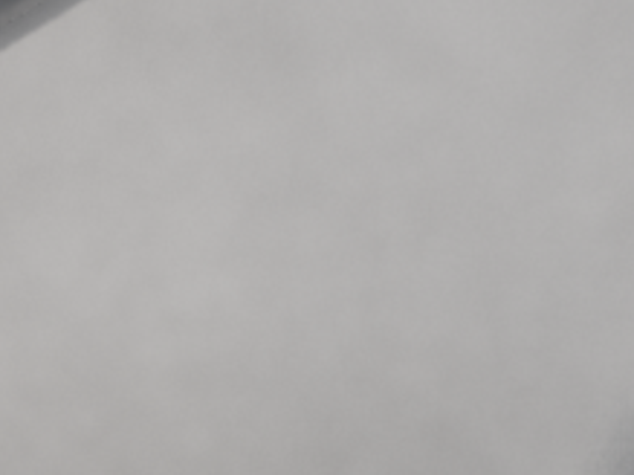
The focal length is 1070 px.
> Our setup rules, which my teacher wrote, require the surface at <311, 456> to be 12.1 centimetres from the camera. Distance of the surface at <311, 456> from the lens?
roughly 23.4 centimetres
